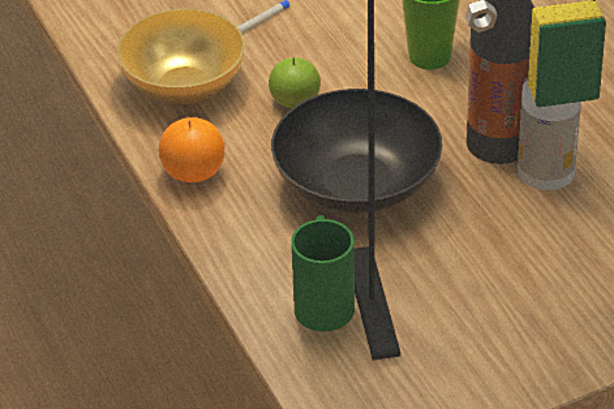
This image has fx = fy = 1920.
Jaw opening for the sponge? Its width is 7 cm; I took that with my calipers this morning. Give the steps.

True span = 7.0 cm (as stated)
There's nothing to calculate: the width is 7.0 cm.
